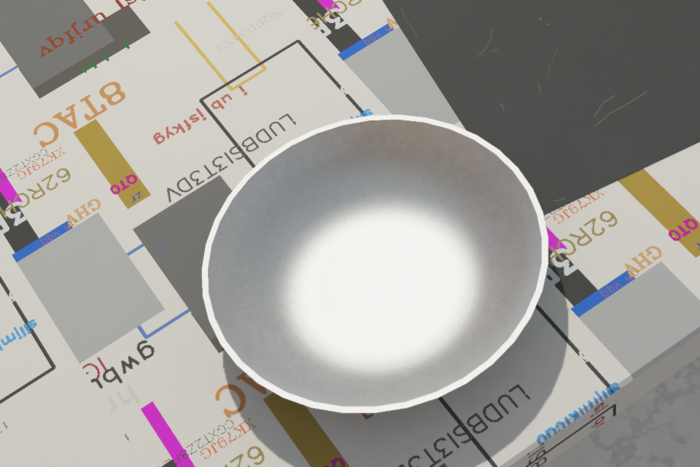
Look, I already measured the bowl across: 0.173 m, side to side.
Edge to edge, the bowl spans 0.173 m.
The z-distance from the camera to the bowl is 0.743 m.
